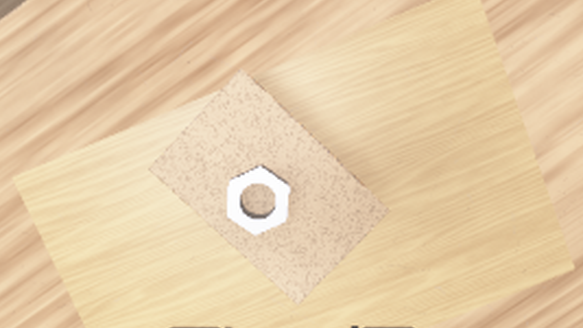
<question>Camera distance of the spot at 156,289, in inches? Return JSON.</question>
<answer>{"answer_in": 16.5}</answer>
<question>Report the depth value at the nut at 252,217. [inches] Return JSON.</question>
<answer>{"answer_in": 12.5}</answer>
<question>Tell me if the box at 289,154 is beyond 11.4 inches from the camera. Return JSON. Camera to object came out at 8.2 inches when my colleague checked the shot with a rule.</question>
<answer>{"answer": false}</answer>
